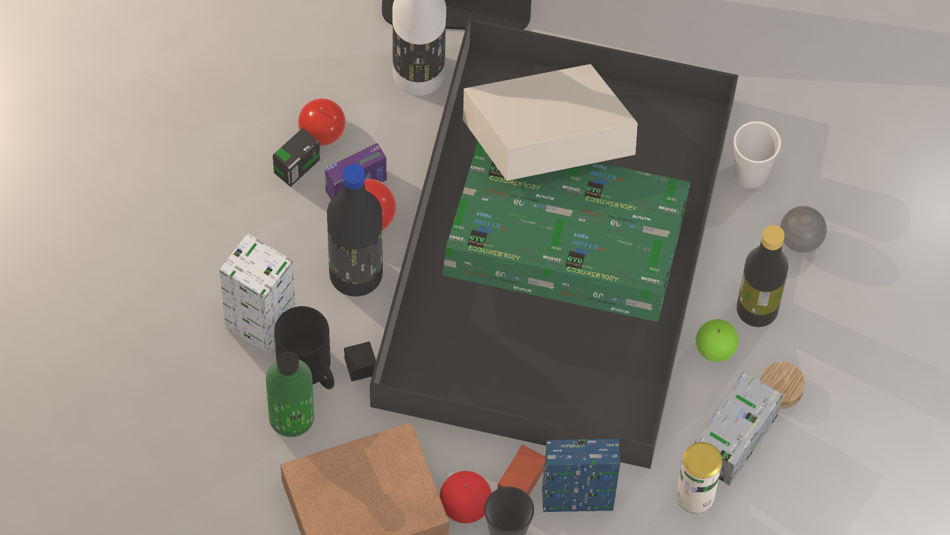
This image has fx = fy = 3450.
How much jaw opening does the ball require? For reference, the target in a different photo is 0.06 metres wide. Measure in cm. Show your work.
Depth ≈ 489.0 cm
Opposite edges: (784, 232), (825, 225)
Apparent size = √((825 - 784)² + (232 - 225)²) = 42 px
Real size = depth · apparent size / focal length = 489.0 · 42 / 3450 = 6.0 cm
